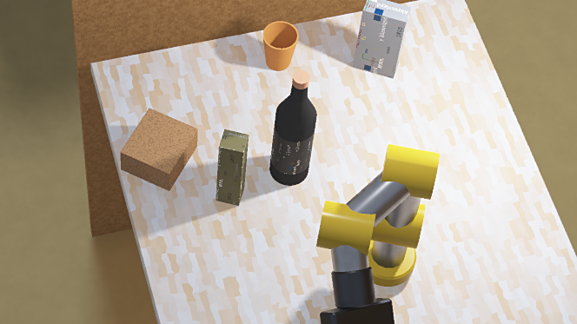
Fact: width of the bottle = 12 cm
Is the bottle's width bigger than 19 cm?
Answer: no
